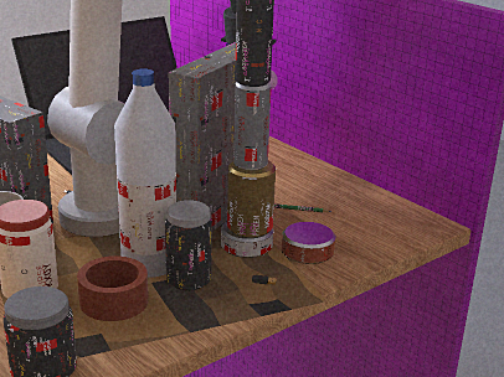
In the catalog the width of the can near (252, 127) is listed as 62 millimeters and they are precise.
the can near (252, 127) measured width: 62 millimeters.
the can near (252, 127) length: 161 millimeters.
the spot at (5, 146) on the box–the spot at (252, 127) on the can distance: 493 millimeters.
